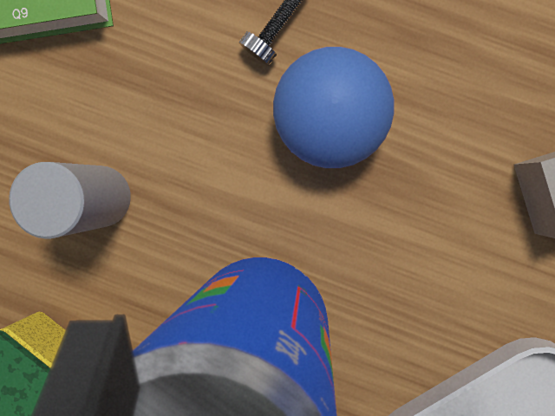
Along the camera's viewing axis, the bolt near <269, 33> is 22.6 cm out.
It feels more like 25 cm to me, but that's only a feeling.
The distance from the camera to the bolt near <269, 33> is 22.6 cm.
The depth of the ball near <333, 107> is 19.3 cm.
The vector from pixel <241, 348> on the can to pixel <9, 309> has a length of 17.2 cm.
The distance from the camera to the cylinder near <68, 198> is 19.2 cm.
